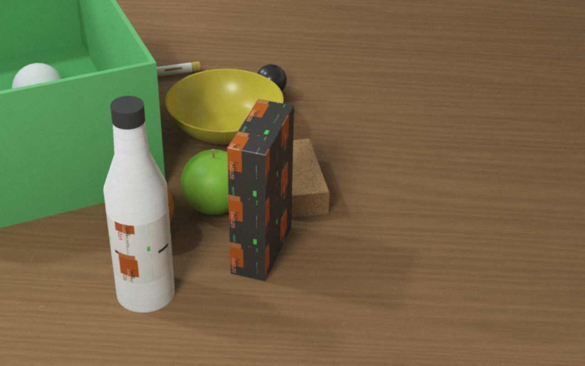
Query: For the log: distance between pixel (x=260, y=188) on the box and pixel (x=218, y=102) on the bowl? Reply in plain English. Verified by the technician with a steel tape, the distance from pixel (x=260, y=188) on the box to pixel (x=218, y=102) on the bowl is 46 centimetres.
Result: No need to estimate: it's 46 centimetres.
